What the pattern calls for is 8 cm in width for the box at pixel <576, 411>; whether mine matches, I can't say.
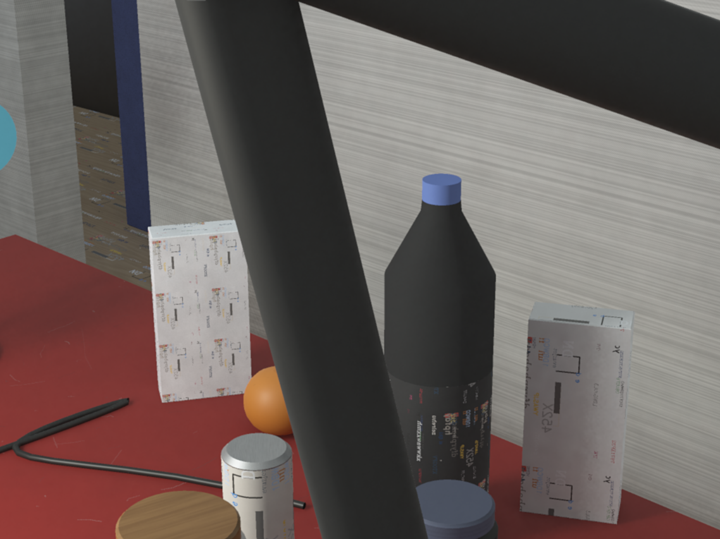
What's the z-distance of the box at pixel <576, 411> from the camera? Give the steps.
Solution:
Real span ≈ 8.4 cm
Edge pixels: (524, 409), (626, 416)
Span in the image = √((626 − 524)² + (416 − 409)²) = 102 px
Focal length ≈ 1370 px
Depth = focal length × real span / span in the image = 1370 × 8.4 / 102 = 112.8 cm
